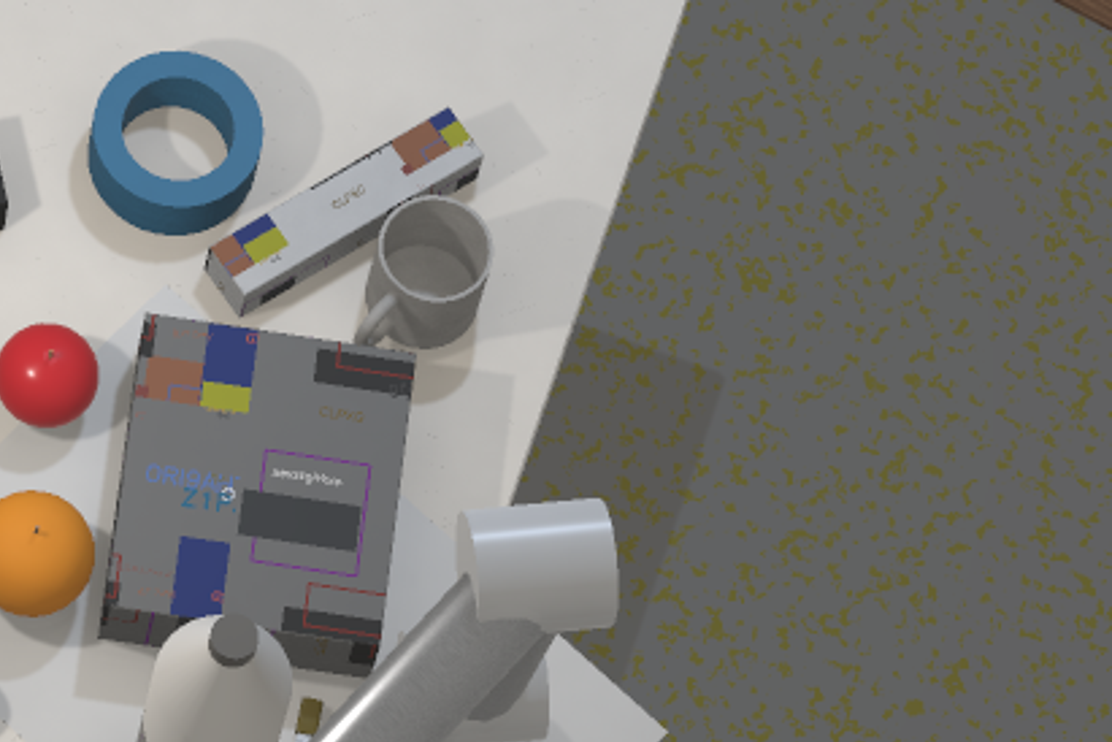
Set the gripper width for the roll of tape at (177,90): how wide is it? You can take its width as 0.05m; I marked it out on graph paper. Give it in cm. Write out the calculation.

Real size = 5.0 cm (as stated)
So the width is 5.0 cm.
